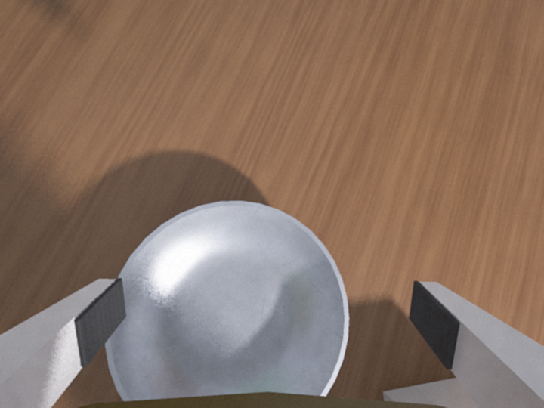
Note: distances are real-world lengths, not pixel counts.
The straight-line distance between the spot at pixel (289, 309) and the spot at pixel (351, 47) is 22.9 centimeters.
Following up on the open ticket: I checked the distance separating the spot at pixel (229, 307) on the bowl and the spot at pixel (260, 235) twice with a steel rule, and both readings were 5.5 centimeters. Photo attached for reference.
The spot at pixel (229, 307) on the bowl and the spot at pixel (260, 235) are 5.5 centimeters apart.
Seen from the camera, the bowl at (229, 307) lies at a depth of 21.1 centimeters.
